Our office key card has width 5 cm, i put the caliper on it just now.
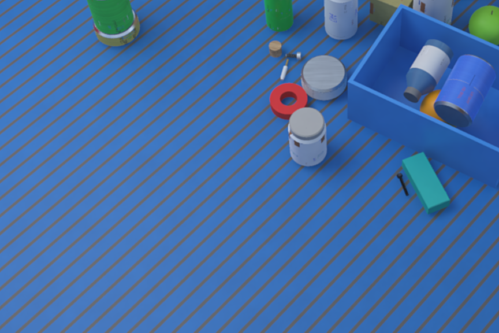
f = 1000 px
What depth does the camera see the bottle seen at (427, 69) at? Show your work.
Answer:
Actual span ≈ 5.5 cm
Edge pixels: (412, 63), (439, 79)
Span in pixels = √((439 - 412)² + (79 - 63)²) = 31 px
Depth = focal length × actual span / span in pixels = 1000 × 5.5 / 31 = 177.4 cm
